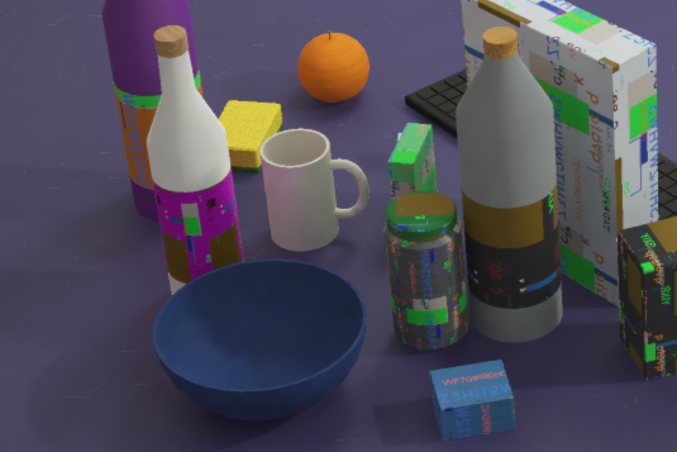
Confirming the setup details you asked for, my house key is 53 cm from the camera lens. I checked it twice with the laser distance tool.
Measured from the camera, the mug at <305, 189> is 228 cm away.
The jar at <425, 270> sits 211 cm from the camera.
